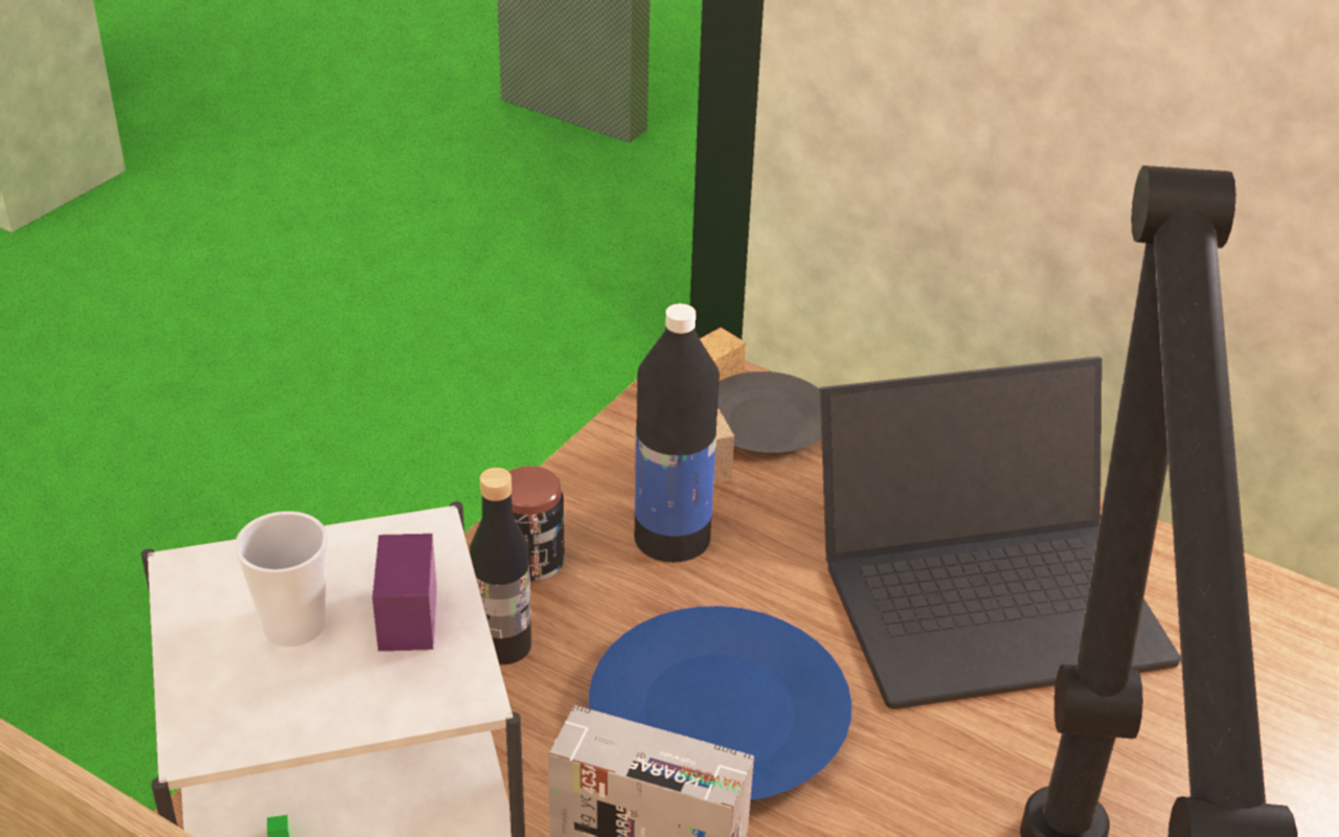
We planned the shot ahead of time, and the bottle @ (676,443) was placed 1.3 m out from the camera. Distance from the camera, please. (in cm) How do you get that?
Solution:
Distance from the camera ≈ 130.0 cm, as given
So the depth is 130.0 cm.
